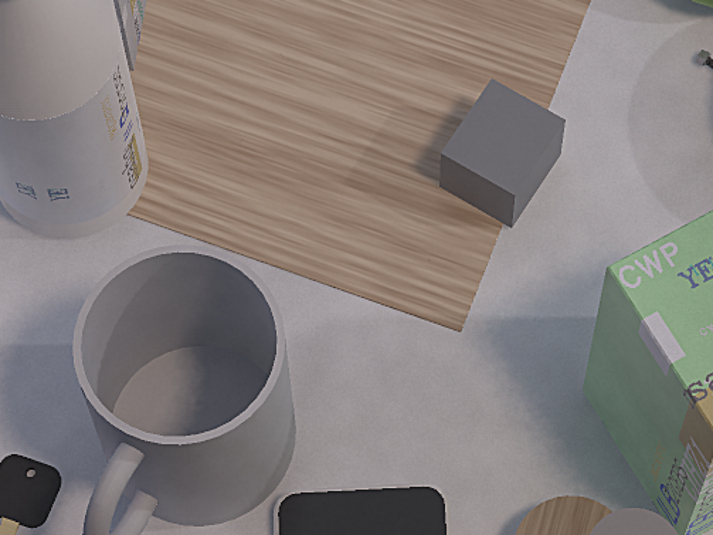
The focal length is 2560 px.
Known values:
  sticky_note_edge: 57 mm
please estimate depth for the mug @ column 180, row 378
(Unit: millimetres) 1043
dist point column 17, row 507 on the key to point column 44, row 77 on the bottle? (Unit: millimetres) 187
